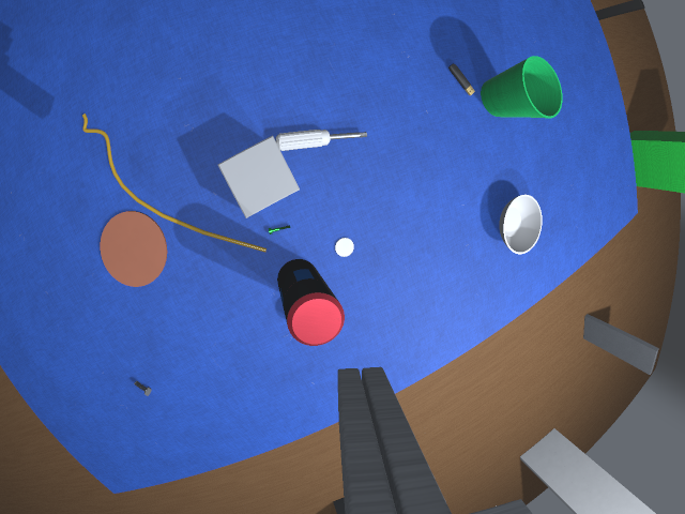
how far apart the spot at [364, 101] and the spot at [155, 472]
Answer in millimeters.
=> 707mm
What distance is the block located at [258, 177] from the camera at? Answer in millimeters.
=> 300mm
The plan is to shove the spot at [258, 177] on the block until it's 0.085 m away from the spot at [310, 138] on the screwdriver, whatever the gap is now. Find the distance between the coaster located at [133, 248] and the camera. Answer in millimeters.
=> 331mm
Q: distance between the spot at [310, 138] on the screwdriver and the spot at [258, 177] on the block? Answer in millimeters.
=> 87mm
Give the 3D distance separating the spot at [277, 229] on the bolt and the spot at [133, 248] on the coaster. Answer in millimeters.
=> 188mm
